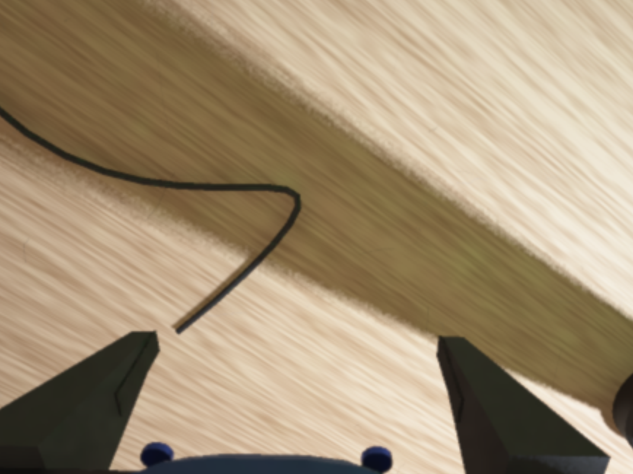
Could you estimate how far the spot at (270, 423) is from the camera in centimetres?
around 35.1cm

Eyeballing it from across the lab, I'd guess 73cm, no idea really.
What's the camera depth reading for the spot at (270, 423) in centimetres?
around 35.1cm

